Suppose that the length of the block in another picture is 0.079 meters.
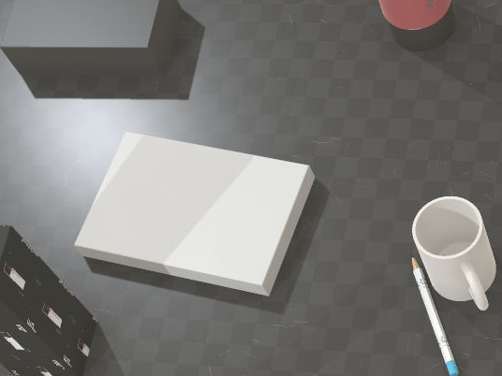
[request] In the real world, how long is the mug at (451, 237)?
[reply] 0.11 meters
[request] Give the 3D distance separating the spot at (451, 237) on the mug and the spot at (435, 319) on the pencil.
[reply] 0.09 meters
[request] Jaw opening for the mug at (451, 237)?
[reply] 0.06 meters
